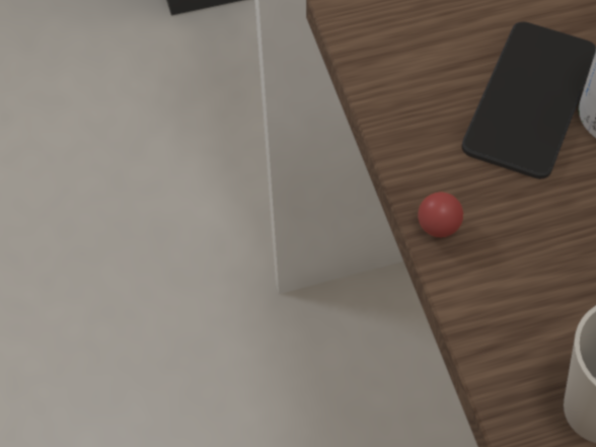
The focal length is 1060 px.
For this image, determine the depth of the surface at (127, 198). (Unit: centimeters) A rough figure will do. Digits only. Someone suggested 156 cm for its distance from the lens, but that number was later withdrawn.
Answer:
186
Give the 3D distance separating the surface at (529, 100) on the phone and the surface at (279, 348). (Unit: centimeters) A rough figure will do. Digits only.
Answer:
89
